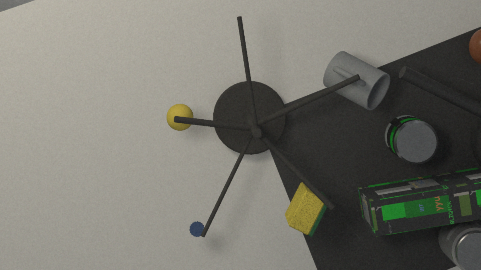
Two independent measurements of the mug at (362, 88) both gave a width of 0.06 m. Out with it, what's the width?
0.06 m
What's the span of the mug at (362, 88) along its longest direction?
around 0.1 m
